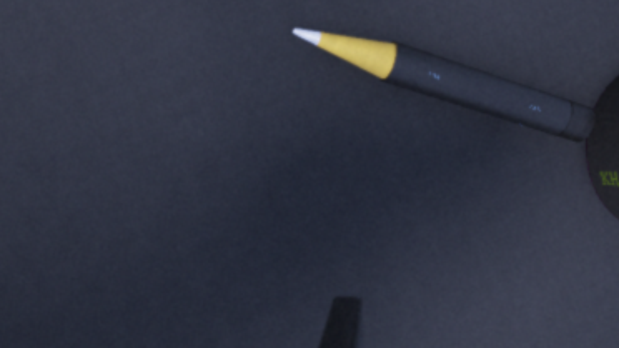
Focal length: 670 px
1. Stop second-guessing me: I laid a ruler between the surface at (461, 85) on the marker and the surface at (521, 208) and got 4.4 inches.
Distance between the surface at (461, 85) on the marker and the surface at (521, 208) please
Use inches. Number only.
4.4
